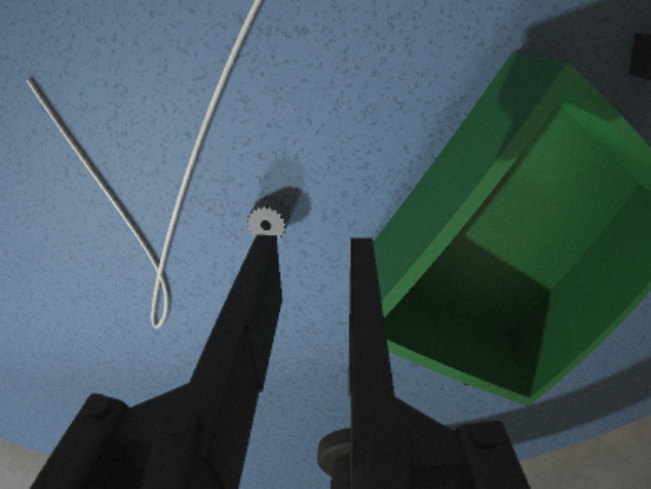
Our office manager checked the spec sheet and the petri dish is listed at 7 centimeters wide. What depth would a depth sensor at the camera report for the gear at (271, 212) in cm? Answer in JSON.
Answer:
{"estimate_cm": 23}
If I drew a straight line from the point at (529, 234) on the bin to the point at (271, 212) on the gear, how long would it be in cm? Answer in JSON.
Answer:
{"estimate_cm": 16}
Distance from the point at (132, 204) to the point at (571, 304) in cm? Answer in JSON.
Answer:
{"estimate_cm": 30}
